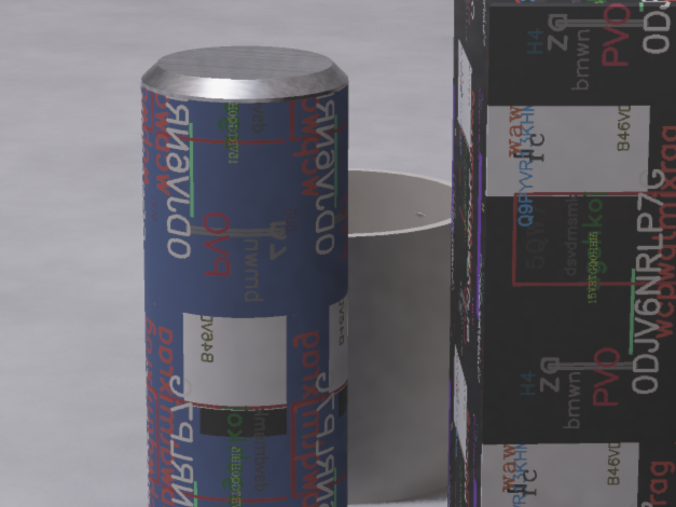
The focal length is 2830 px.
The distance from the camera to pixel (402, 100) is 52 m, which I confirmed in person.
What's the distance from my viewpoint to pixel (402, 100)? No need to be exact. I think there's been a mix-up: it looks like 52 in, not 52 m.
